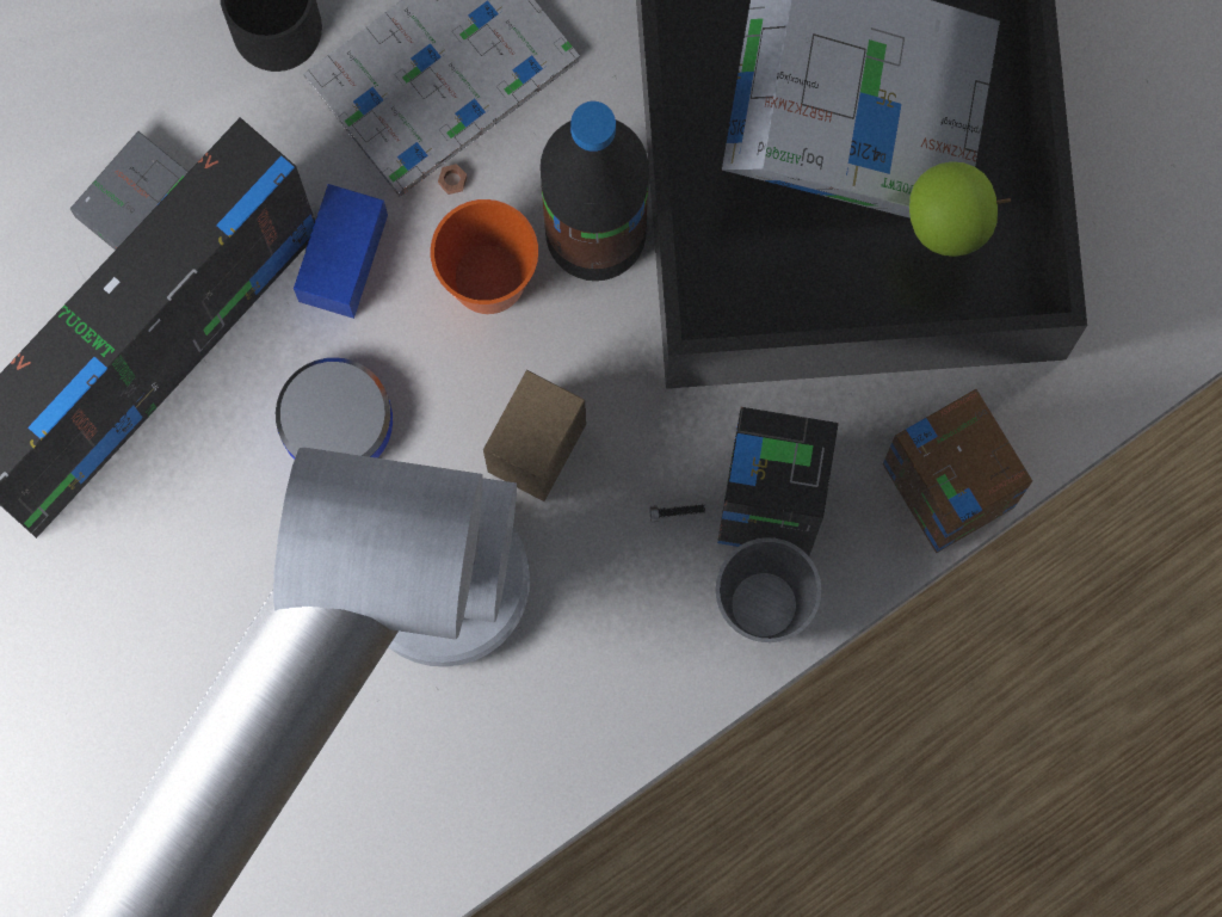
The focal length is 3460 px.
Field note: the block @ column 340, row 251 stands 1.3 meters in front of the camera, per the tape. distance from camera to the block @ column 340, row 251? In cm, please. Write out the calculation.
Distance = 130.0 cm (your figure)
Answer: 130.0 cm
